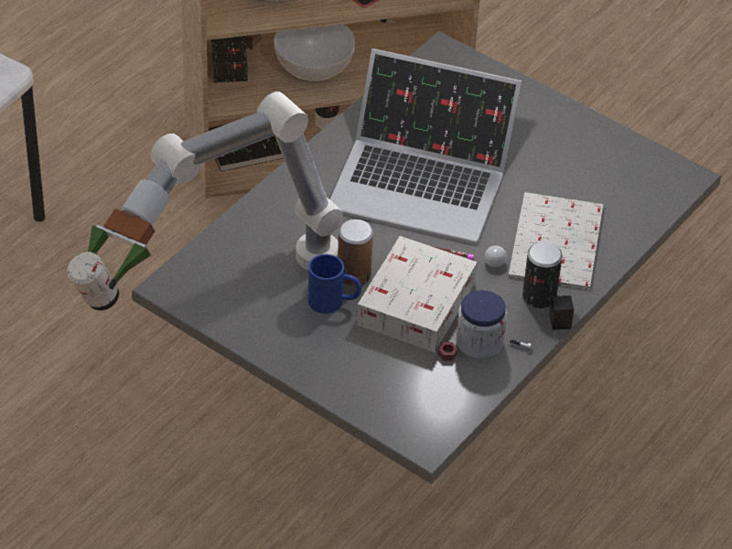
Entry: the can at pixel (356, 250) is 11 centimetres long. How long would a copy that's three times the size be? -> 33 centimetres
